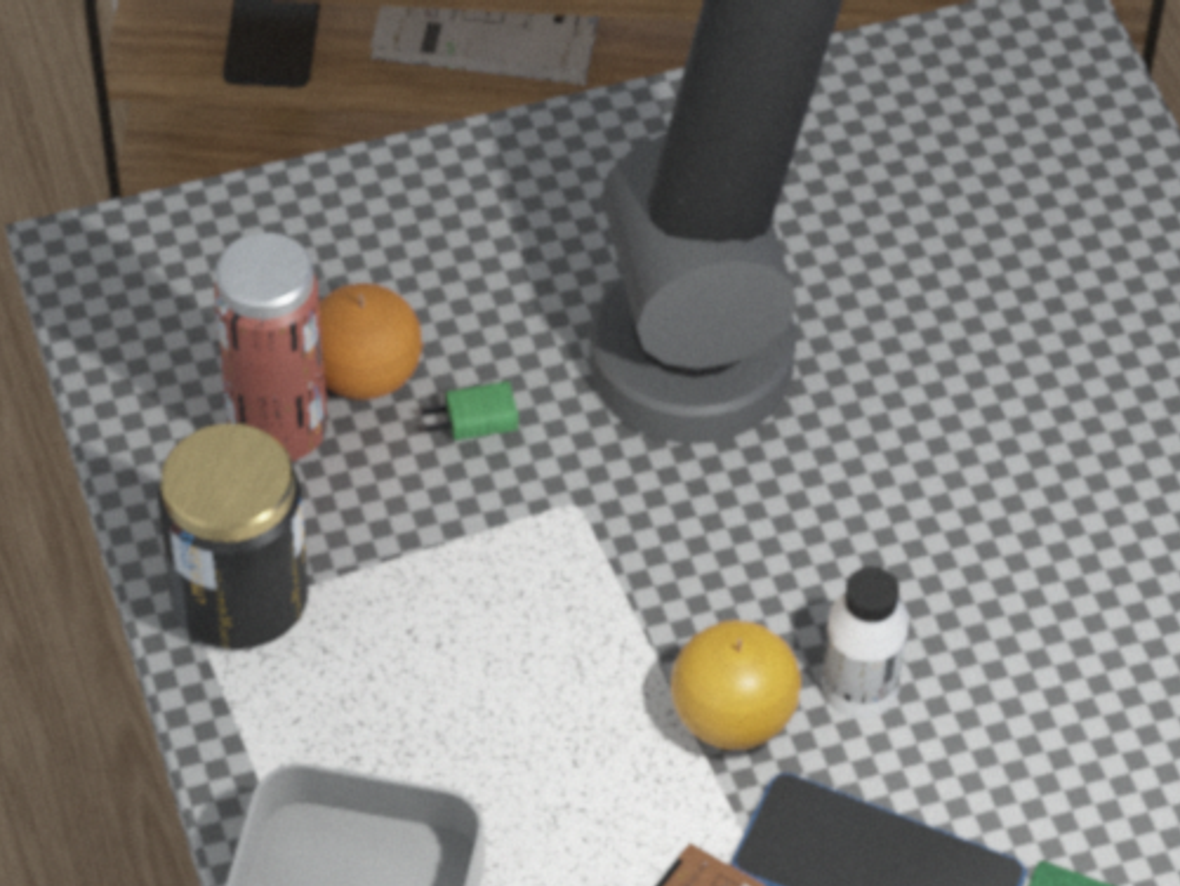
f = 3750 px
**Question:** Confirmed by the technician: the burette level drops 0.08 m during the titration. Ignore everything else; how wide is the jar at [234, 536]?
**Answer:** Around 0.08 m.

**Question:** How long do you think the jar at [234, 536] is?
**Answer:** Around 0.14 m.

